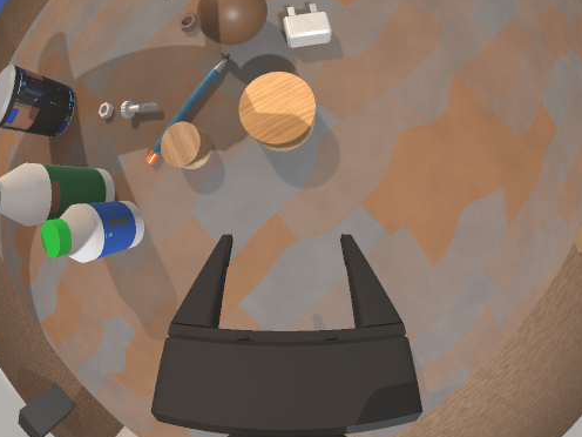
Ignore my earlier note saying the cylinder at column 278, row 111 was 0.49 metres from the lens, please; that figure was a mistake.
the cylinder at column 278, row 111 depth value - 0.19 metres.
